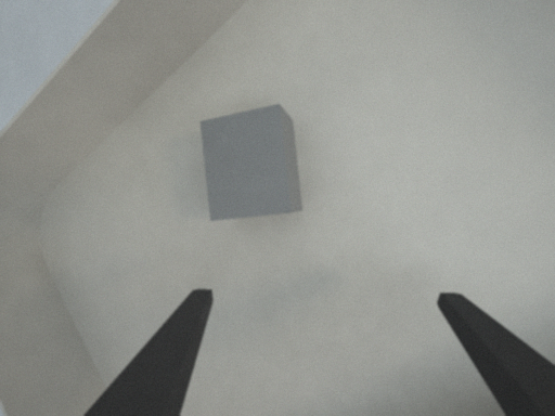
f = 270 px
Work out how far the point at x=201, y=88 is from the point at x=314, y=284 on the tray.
112 mm

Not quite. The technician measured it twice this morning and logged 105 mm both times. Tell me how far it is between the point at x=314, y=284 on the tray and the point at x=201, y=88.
105 mm

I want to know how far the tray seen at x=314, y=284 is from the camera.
117 mm

